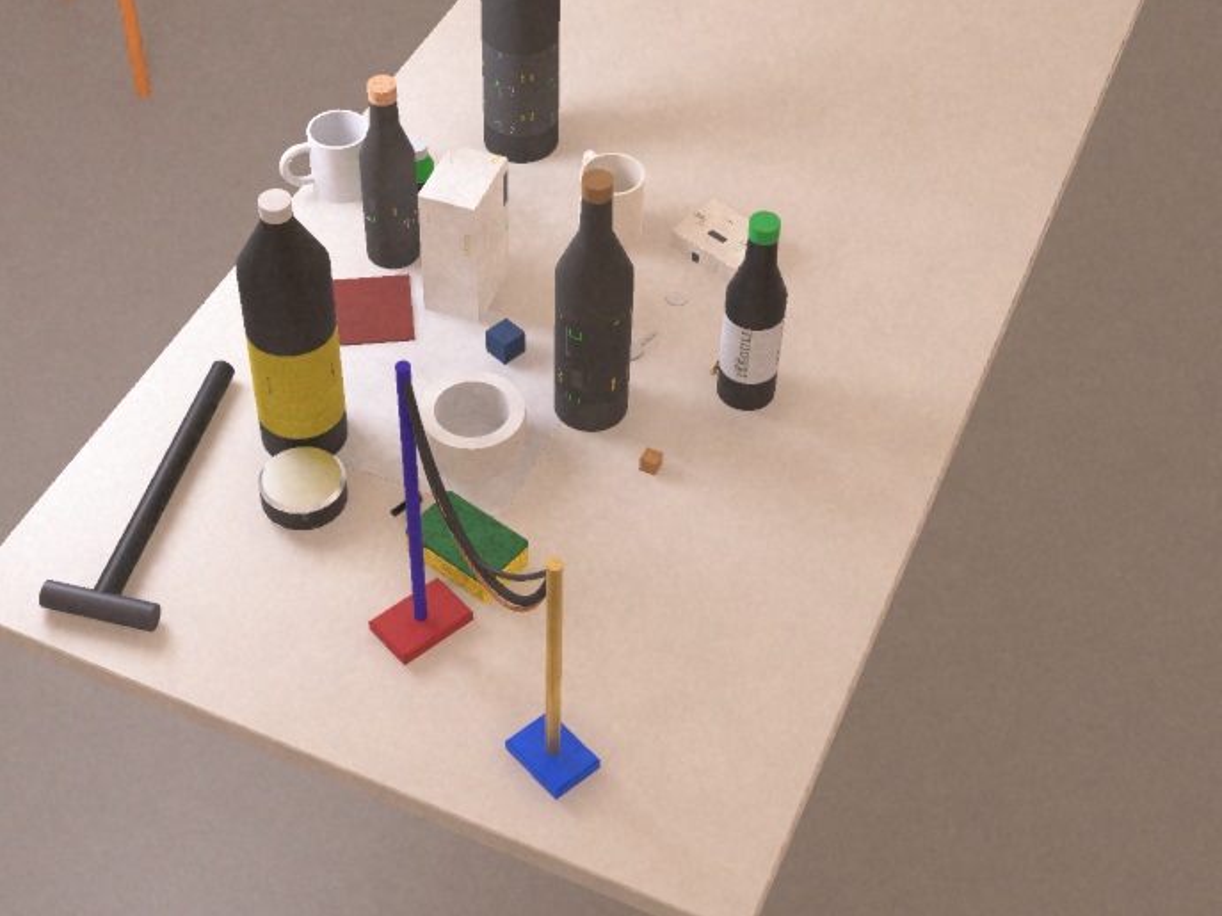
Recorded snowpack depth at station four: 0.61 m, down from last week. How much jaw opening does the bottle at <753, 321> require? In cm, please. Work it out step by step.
Depth ≈ 186.9 cm
Edges: (724, 307), (784, 314)
Apparent span = √((784 - 724)² + (314 - 307)²) = 60 px
Focal length ≈ 1910 px
True span = depth · apparent span / focal length = 186.9 · 60 / 1910 = 5.9 cm
